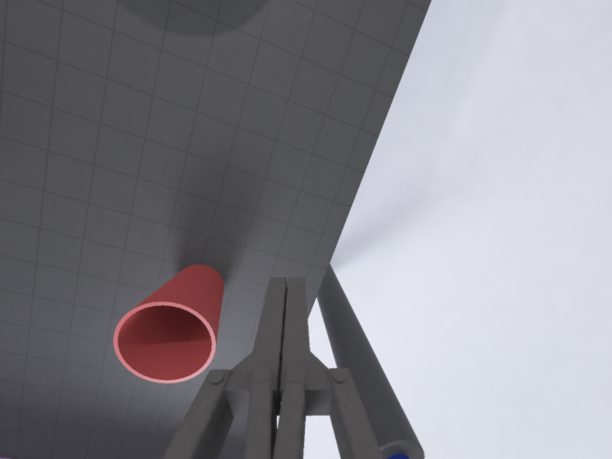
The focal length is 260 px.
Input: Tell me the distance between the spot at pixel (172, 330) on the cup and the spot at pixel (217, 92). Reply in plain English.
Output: Straight-line distance, the spot at pixel (172, 330) on the cup to the spot at pixel (217, 92): 23.1 cm.
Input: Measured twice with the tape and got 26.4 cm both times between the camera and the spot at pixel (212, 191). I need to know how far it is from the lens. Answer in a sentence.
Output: The spot at pixel (212, 191) has a depth from the camera of 26.4 cm.
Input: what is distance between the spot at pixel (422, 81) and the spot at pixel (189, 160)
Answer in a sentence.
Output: A straight line from the spot at pixel (422, 81) to the spot at pixel (189, 160) would be 93 cm long.
